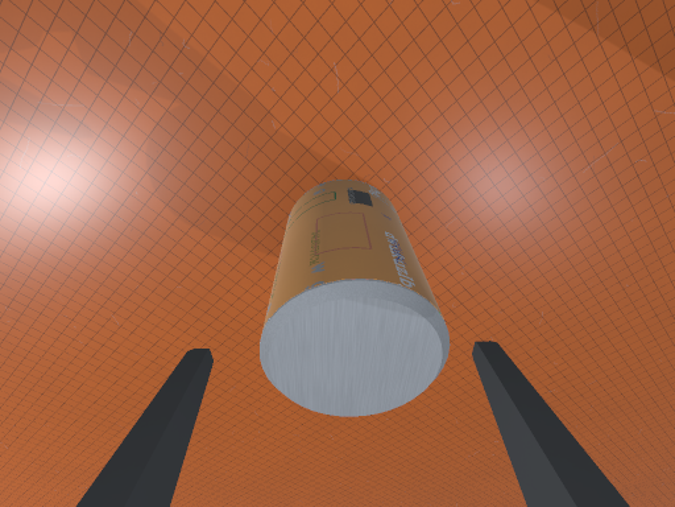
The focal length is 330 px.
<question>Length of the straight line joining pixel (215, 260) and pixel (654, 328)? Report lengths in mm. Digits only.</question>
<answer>359</answer>
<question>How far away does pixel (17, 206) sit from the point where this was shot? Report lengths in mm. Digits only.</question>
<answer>203</answer>
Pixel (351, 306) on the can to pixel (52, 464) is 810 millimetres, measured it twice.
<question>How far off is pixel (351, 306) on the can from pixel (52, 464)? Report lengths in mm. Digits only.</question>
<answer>810</answer>
